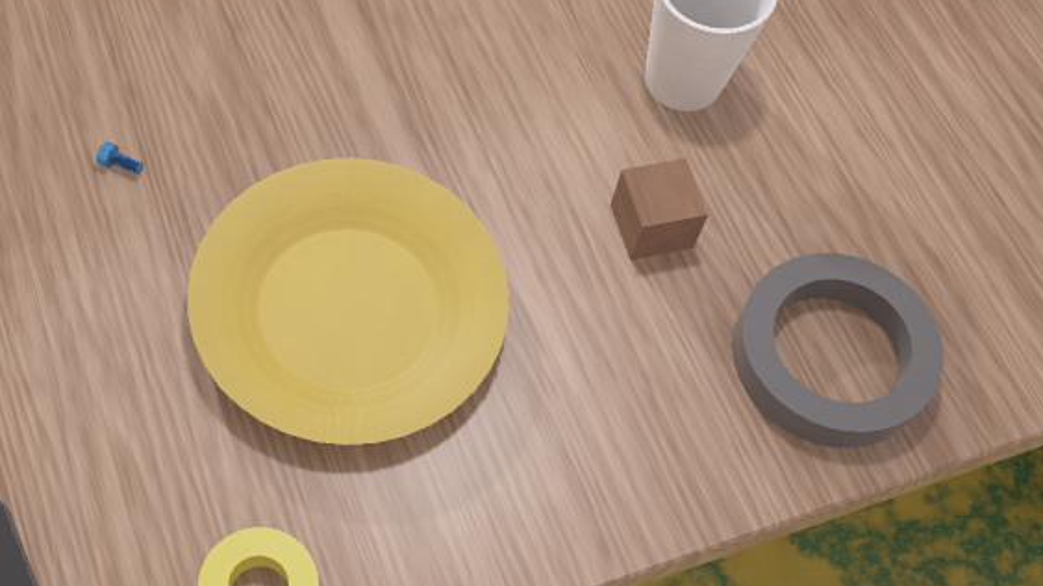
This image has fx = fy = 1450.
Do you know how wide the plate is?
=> 18.2 cm
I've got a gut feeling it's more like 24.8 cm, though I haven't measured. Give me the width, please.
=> 18.2 cm
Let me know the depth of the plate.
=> 84.4 cm
